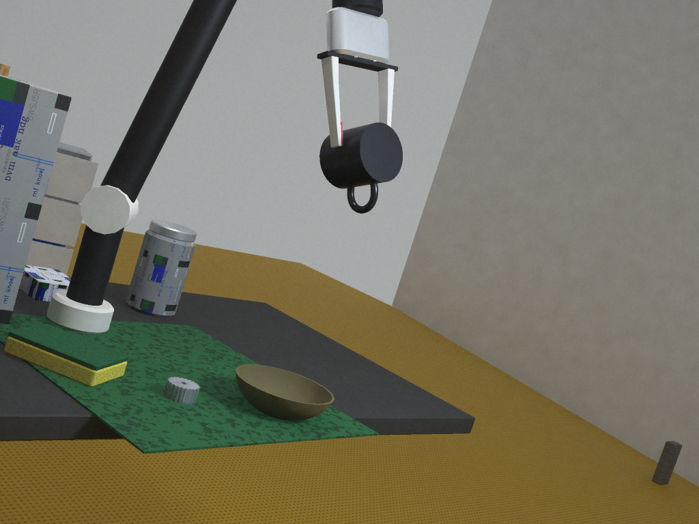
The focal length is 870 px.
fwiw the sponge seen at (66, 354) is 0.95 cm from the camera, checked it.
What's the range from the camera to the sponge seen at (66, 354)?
Roughly 0.946 m. The 0.95 cm figure must have the wrong number or unit.

